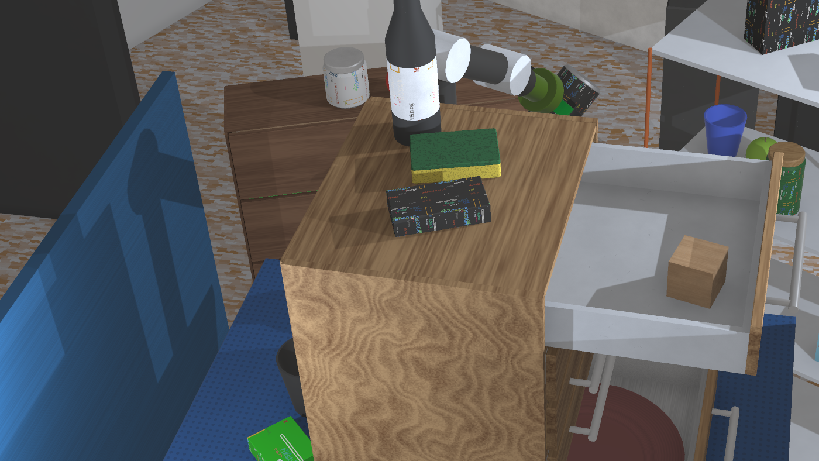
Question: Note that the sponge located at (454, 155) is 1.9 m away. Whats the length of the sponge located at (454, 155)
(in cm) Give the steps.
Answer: Distance from the camera ~ 190.0 cm, as given
Edge pixels: (411, 159), (499, 152)
Apparent span = sqrt((499 - 411)**2 + (159 - 152)**2) = 88 px
Focal length ~ 1370 px
Actual span = distance from the camera * apparent span / focal length = 190.0 * 88 / 1370 = 12.2 cm
